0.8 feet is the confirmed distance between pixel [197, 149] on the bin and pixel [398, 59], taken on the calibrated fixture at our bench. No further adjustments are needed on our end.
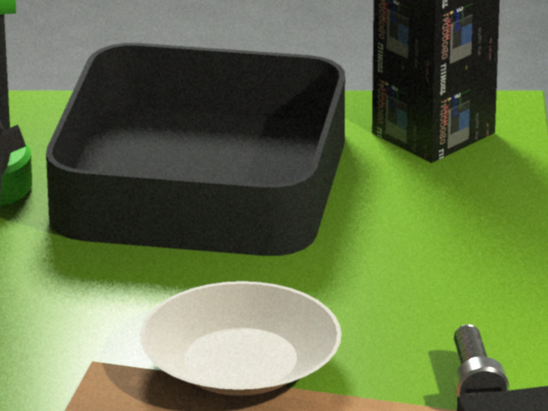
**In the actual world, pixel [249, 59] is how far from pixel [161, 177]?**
Roughly 1 foot

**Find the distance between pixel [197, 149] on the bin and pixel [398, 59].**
0.8 feet

